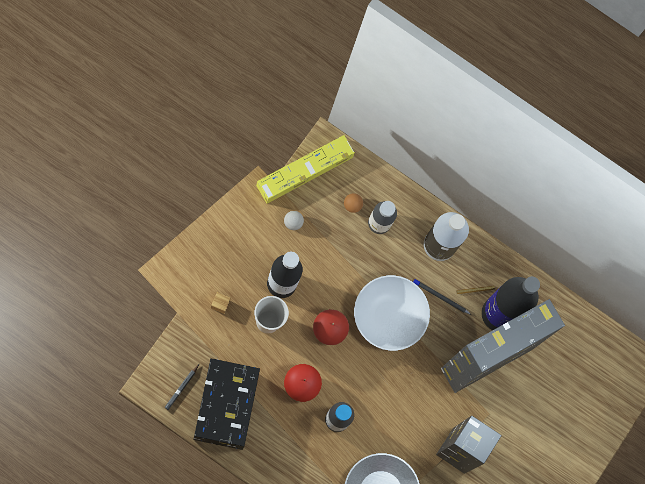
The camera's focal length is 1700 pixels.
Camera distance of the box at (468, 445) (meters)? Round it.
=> 3.2m, roughly.
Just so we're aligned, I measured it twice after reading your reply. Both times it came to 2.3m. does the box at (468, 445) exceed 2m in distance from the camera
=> yes
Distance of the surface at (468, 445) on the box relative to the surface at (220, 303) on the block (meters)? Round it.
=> I get 0.4m.
